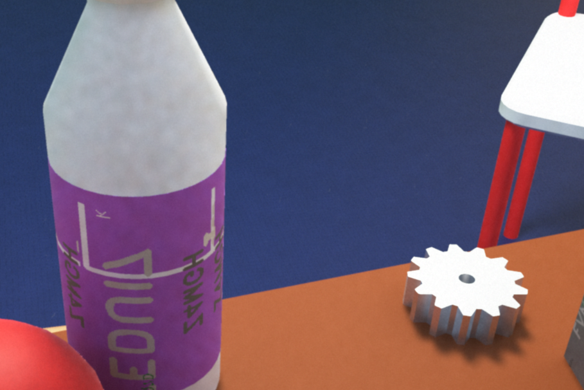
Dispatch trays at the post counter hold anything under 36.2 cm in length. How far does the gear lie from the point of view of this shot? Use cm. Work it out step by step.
Actual size ≈ 4.8 cm
Endpoints: (407, 278), (522, 311)
Size in the image = √((522 − 407)² + (311 − 278)²) = 120 px
Focal length ≈ 870 px
Depth = focal length × actual size ÷ size in the image = 870 × 4.8 ÷ 120 = 34.8 cm
